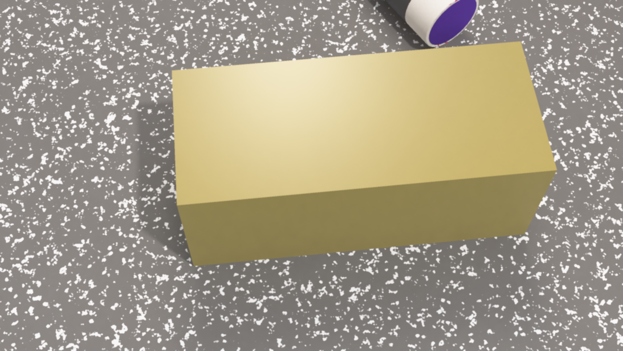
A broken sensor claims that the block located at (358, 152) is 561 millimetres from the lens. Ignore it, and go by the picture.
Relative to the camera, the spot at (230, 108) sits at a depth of 279 millimetres.
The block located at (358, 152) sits 271 millimetres from the camera.
